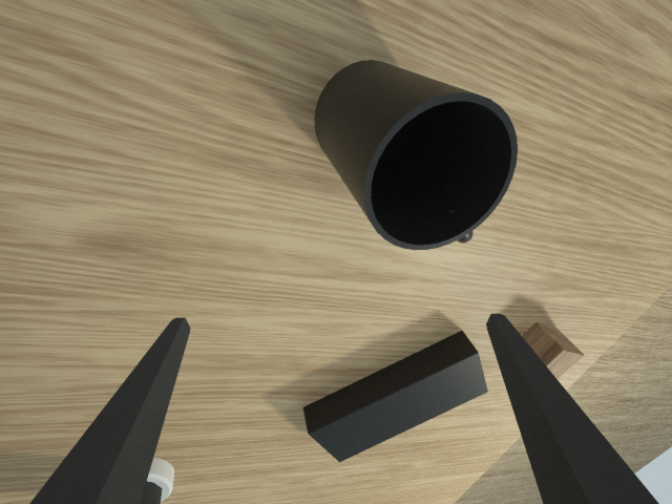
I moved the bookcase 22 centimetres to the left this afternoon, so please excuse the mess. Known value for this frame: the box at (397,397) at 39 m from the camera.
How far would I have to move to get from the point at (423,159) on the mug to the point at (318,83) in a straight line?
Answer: About 8.2 centimetres, straight-line.
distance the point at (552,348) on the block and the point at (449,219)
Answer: ~32.1 centimetres
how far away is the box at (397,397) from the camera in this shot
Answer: I think there's been a mix-up: it looks like 38.6 centimetres, not 39 m.
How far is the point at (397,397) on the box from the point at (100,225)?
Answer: Straight line: 32.6 centimetres.
